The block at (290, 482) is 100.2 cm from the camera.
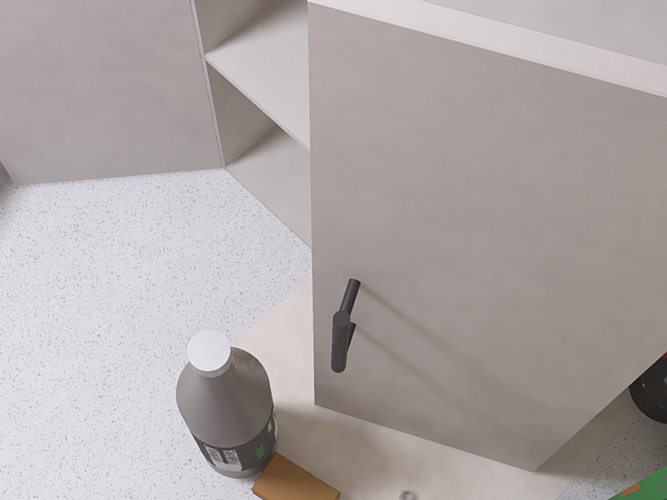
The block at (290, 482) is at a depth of 100.2 cm.
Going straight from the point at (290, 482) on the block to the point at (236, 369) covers 24.5 cm.
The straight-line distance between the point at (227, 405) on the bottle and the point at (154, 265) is 34.1 cm.
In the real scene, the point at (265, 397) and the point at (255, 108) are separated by 37.8 cm, point to point.
